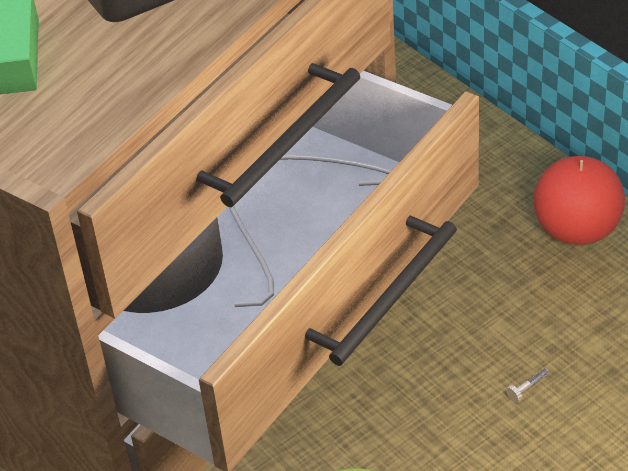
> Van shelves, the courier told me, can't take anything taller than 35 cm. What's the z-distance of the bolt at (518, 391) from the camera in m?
1.29m
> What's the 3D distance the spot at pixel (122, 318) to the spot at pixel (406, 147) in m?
0.268m
